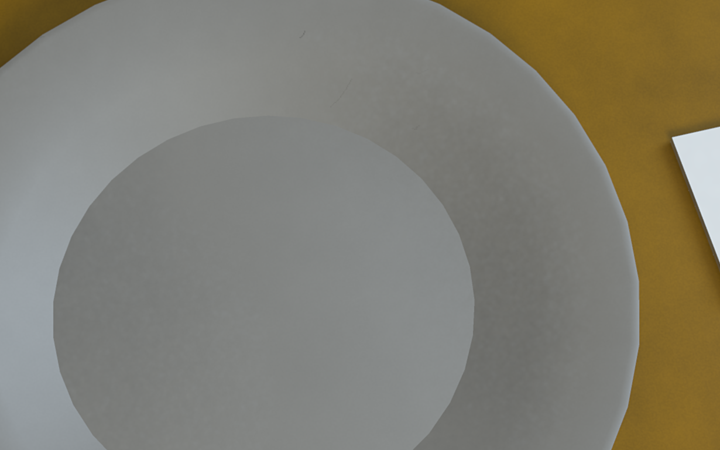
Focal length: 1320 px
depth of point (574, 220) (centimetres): 45.6
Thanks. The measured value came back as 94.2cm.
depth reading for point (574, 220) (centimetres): 94.2
